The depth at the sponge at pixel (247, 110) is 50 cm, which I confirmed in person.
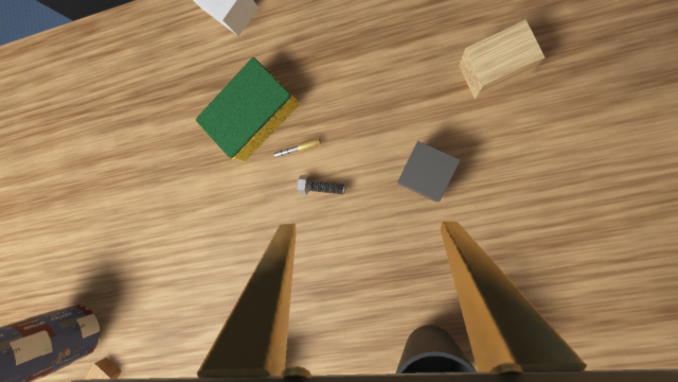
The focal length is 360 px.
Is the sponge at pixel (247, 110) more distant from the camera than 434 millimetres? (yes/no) Yes.
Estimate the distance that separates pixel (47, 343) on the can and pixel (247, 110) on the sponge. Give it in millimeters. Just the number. 428
